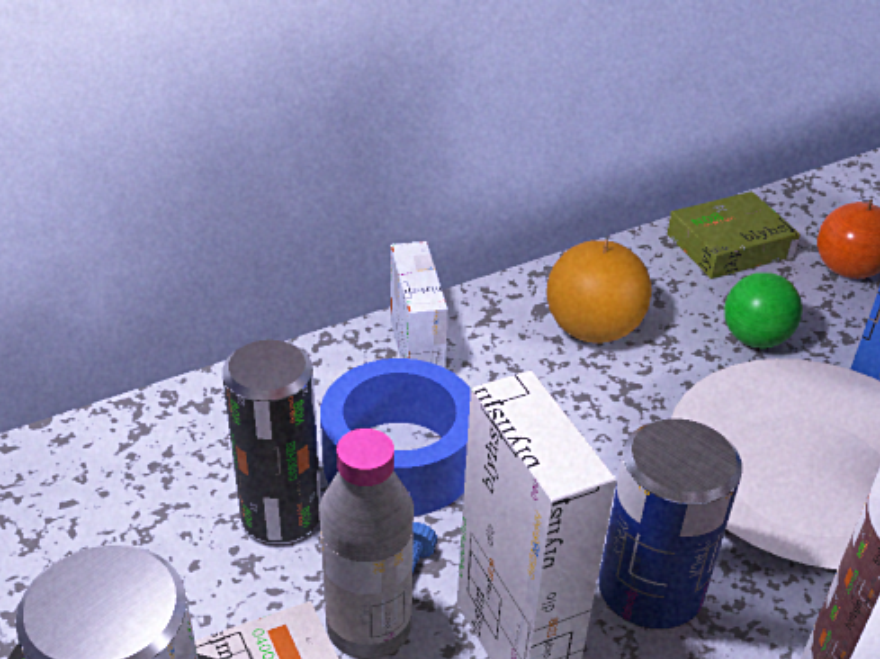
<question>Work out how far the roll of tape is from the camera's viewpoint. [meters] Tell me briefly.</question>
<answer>Roughly 0.844 m.</answer>
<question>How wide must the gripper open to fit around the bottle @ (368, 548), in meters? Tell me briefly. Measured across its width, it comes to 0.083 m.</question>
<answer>0.083 m</answer>
